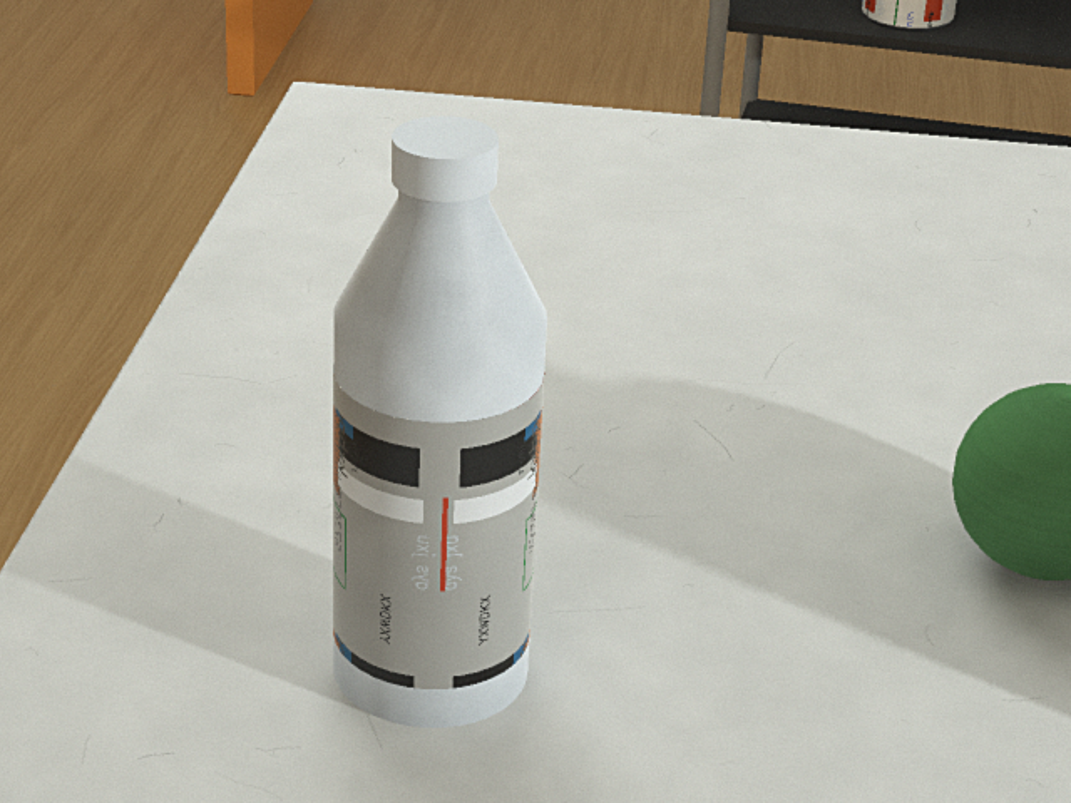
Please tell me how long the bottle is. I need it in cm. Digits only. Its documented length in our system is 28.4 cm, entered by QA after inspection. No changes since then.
28.4
